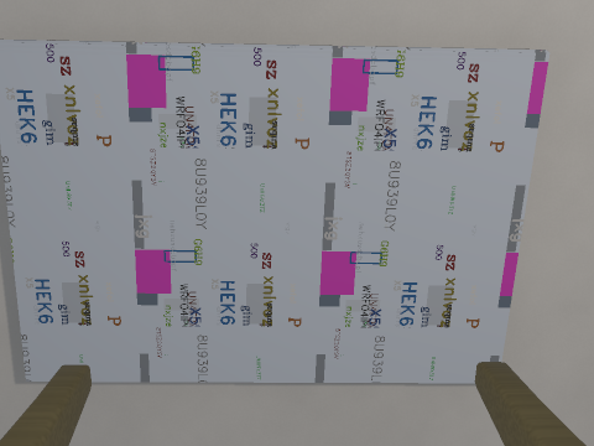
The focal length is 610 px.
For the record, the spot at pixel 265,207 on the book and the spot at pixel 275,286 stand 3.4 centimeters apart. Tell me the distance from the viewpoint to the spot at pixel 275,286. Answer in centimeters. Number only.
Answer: 24.8
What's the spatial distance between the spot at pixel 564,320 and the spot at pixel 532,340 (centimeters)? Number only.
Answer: 1.6
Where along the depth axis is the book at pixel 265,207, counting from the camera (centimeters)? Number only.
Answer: 23.8
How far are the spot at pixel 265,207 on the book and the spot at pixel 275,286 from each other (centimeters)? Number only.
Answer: 3.4
